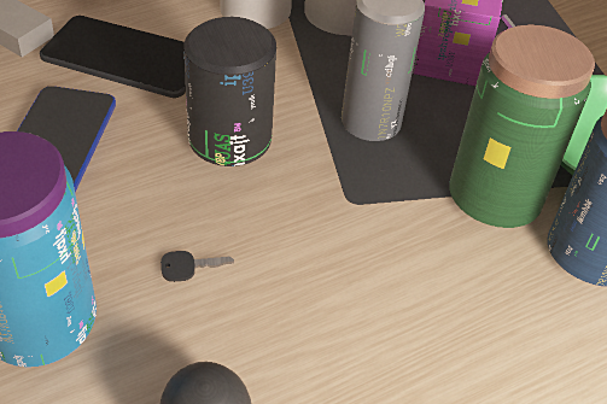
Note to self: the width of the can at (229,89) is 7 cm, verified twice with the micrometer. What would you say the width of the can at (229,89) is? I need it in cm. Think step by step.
Real span ≈ 7.0 cm (given)
No estimate is needed, so the answer is 7.0 cm.
